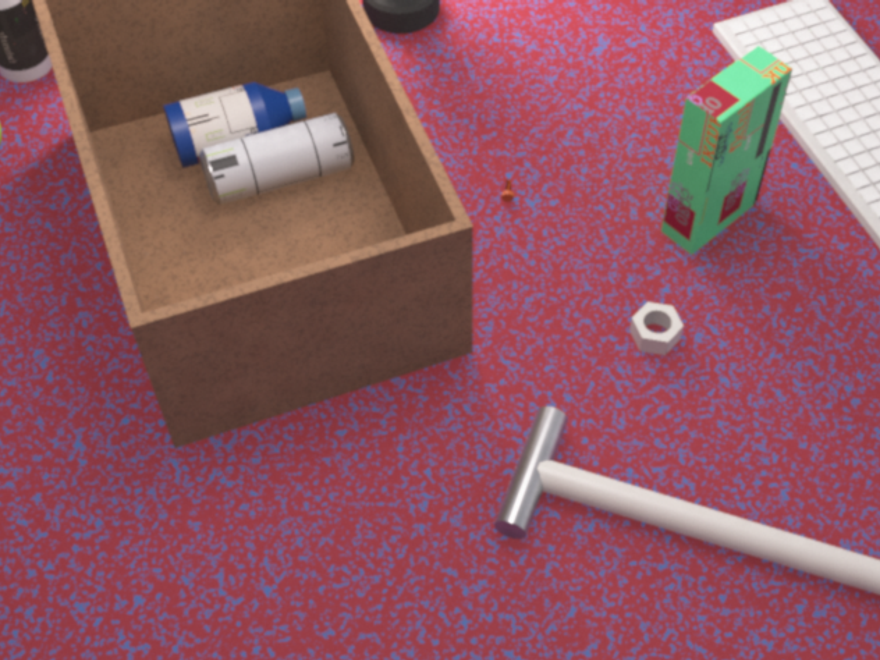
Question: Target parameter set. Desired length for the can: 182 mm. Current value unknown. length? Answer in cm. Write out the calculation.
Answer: Distance from the camera ≈ 118.8 cm
Edge pixels: (204, 178), (350, 139)
Size in the image = √((350 − 204)² + (178 − 139)²) = 151 px
Focal length ≈ 1310 px
Real size = distance from the camera × size in the image / focal length = 118.8 × 151 / 1310 = 13.7 cm
